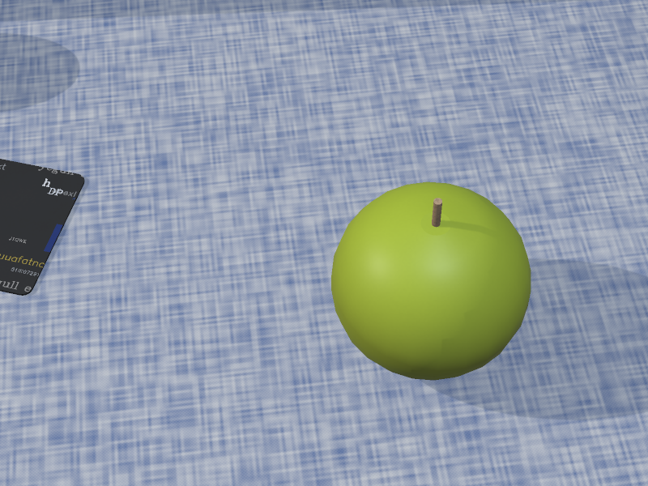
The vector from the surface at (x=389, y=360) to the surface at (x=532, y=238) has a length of 0.087 metres.
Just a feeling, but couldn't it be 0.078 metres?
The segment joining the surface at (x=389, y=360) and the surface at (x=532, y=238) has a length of 0.087 metres.
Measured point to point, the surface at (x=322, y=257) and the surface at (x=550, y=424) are 0.096 metres apart.
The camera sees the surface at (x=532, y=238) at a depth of 0.44 metres.
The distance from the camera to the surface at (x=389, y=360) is 0.38 metres.
